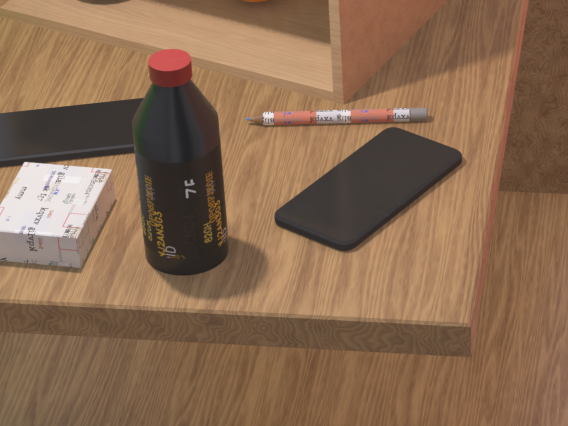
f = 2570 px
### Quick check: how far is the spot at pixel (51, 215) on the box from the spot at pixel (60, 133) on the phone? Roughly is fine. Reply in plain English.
That's roughly 14 centimetres.

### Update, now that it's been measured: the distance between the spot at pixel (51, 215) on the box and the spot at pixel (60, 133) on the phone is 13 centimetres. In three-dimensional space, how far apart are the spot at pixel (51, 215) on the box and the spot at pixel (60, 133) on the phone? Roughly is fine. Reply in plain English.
Based on your figure, 13 centimetres.

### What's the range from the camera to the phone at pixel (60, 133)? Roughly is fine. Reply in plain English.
181 centimetres.

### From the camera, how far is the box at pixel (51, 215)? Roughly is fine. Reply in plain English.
That's 170 centimetres.

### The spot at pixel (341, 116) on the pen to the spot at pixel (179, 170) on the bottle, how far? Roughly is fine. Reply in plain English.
I get 22 centimetres.

